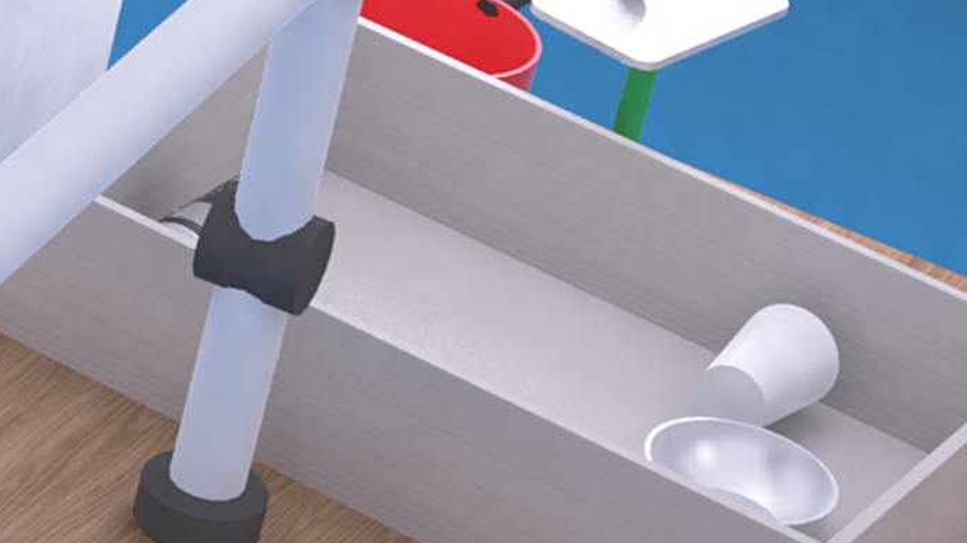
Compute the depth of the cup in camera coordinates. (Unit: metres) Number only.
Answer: 3.35
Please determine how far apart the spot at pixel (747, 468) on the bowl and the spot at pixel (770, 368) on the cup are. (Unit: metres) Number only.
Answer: 0.08
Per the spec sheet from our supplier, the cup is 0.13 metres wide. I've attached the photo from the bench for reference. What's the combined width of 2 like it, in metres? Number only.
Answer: 0.26
